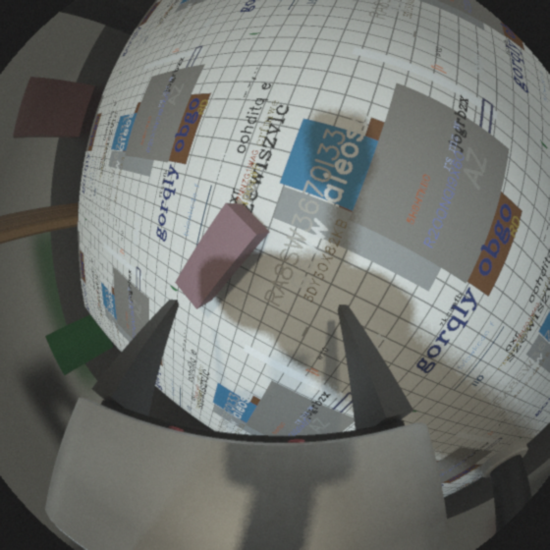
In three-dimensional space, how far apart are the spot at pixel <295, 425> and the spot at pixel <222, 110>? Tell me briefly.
roughly 32.3 cm

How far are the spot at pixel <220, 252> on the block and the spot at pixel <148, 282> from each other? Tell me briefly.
Somewhere around 13.8 cm.

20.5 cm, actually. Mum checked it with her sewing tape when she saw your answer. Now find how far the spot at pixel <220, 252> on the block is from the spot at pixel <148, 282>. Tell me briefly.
It's 20.5 cm, as stated.

